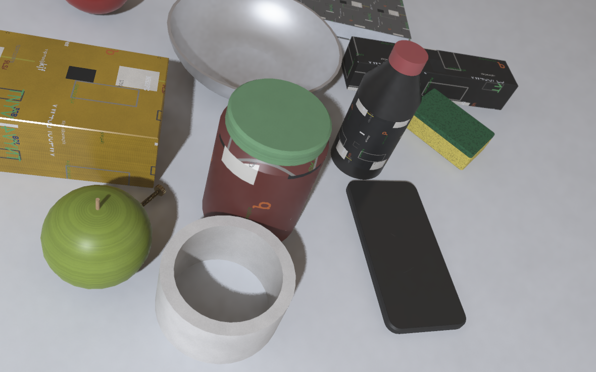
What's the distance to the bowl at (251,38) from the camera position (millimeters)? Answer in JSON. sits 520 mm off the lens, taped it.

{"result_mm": 520}

